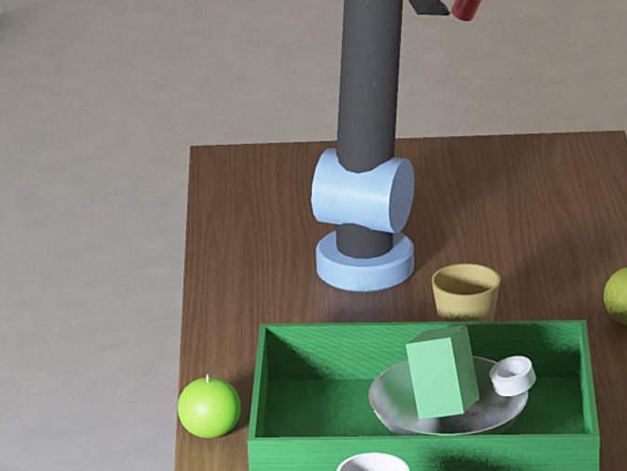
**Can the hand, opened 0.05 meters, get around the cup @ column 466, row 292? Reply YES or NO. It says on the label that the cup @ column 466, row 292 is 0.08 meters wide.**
NO

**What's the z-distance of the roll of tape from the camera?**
3.23 meters

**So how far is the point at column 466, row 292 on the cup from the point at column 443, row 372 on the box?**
0.3 meters

